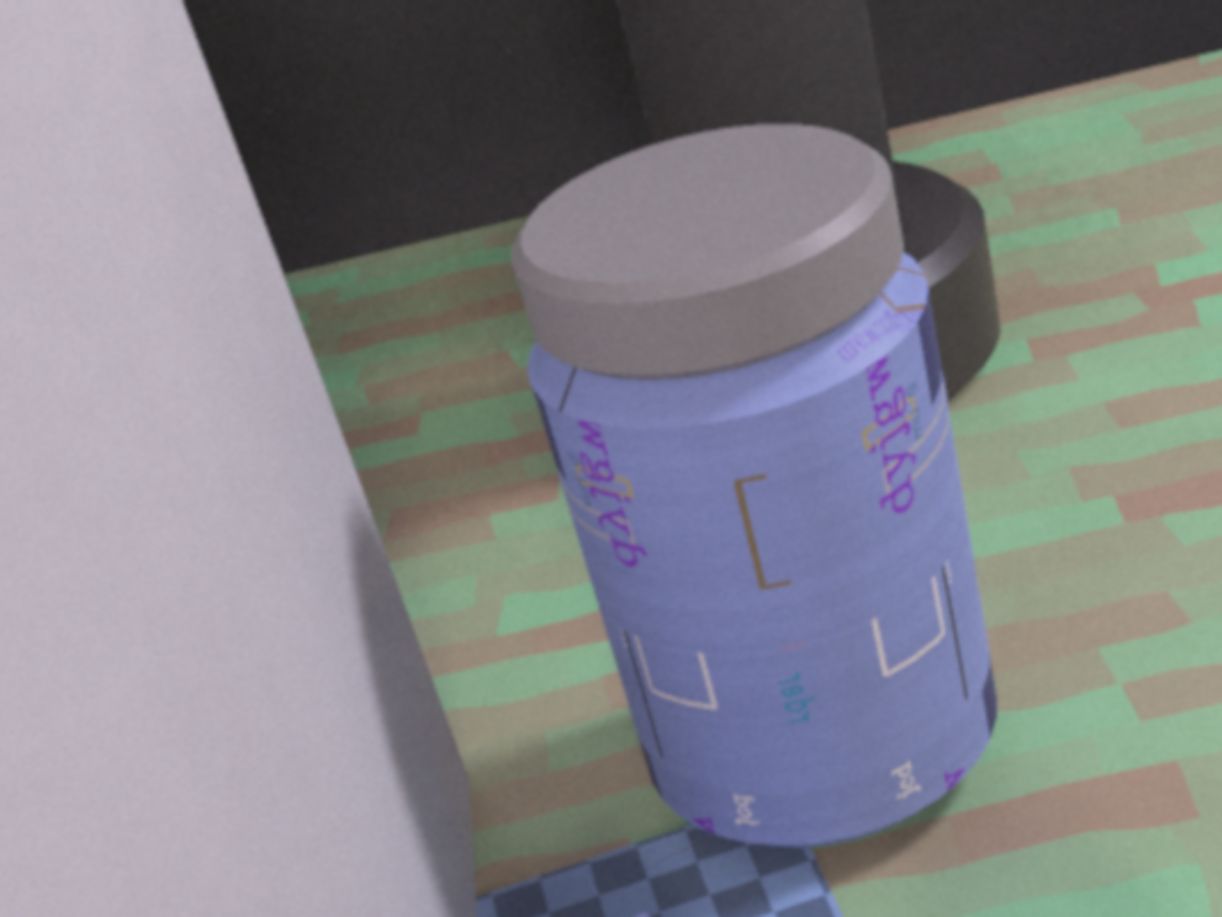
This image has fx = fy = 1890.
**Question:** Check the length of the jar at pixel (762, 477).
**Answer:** 11.2 cm

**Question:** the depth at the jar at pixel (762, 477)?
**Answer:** 26.1 cm

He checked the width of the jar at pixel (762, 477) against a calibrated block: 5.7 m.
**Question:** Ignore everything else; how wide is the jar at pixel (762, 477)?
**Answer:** 5.7 m can't be right. It looks like about 5.7 cm.

